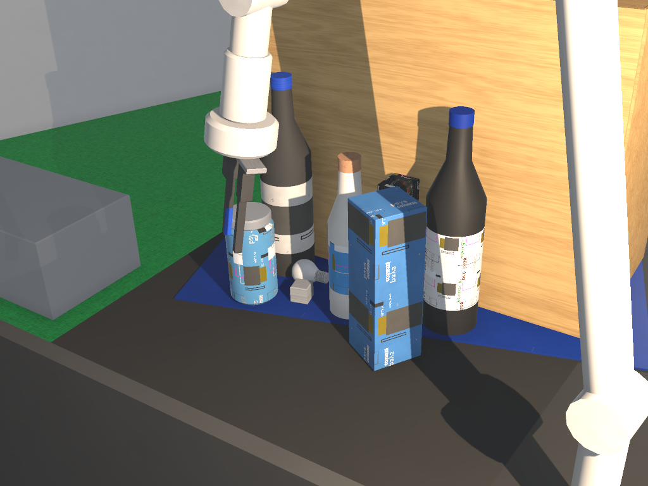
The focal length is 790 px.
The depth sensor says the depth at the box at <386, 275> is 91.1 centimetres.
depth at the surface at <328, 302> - 110.8 centimetres
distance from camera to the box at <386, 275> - 91.1 centimetres
